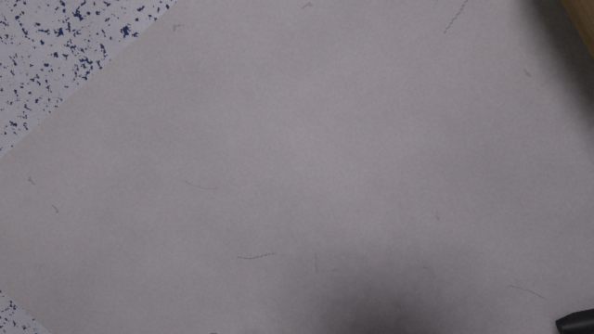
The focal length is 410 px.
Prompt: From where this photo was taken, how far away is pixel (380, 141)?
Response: About 14cm.

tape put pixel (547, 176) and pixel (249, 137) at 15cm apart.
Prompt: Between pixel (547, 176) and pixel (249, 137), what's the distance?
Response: I get 15cm.

